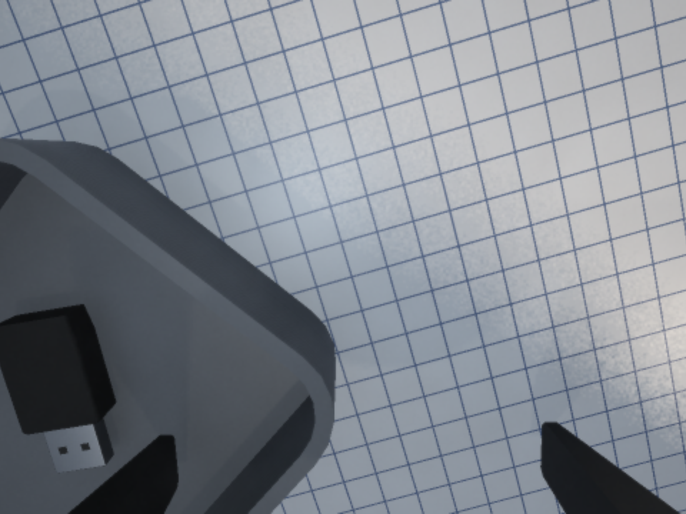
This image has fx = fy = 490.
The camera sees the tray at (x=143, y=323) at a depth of 4.5 inches.
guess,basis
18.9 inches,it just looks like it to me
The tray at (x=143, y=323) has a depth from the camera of 4.5 inches.
